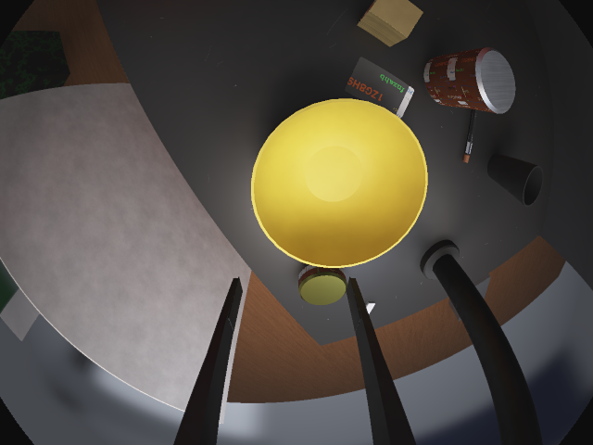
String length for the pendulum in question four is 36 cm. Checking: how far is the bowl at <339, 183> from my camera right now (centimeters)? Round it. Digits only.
28
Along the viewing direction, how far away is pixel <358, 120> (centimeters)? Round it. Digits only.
22
